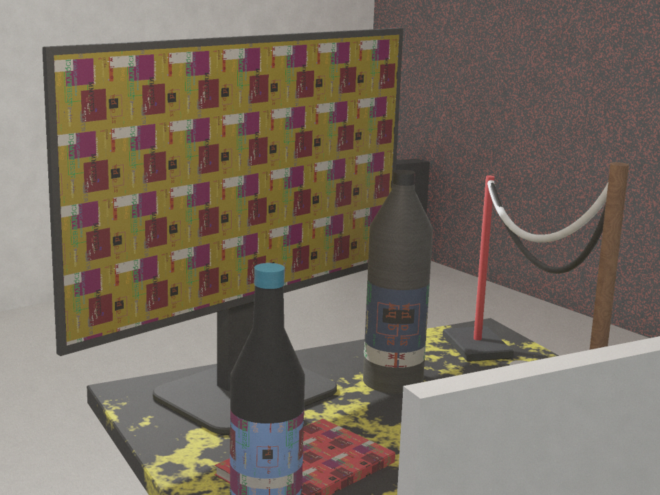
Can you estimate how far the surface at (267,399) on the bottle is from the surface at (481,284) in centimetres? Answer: 66cm
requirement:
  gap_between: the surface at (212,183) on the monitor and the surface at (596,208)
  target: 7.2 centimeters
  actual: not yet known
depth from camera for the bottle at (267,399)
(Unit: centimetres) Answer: 102.4cm
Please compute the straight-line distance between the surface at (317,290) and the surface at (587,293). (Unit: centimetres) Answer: 105.5cm
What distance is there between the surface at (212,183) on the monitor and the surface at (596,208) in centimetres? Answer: 47.6cm
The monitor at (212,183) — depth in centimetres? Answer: 131.5cm
